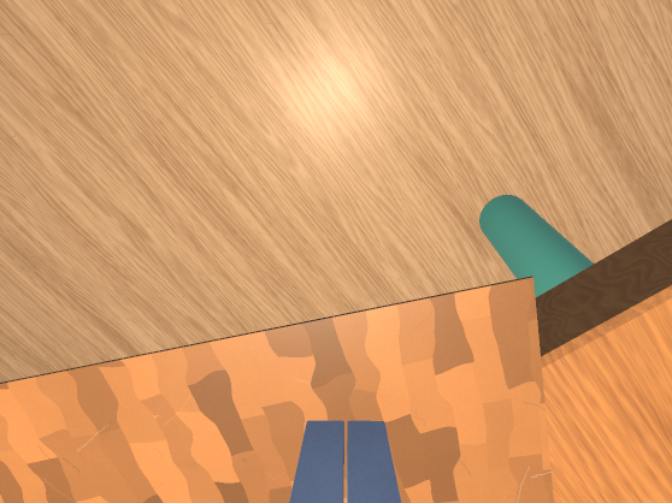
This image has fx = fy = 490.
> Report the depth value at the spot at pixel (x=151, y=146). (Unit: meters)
0.835 m
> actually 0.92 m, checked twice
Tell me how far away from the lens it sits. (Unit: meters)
0.92 m
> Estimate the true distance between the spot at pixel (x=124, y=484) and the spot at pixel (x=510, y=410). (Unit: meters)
0.133 m
